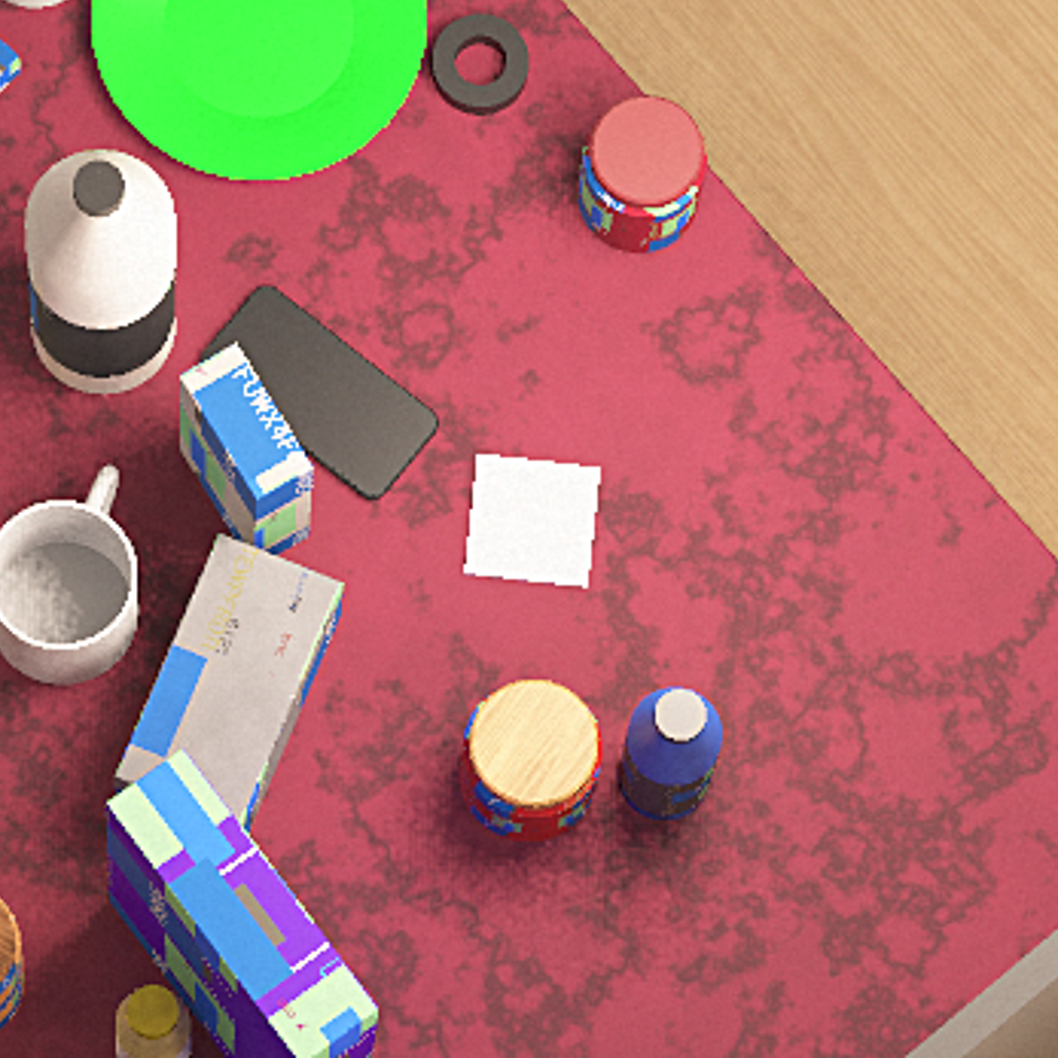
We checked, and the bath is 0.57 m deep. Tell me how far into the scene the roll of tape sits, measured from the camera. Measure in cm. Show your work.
True size ~ 5.6 cm
Edge pixels: (434, 65), (525, 65)
Size in the image = 525 - 434 = 91 px
Focal length ~ 8370 px
Depth = focal length * true size / size in the image = 8370 * 5.6 / 91 = 515.1 cm
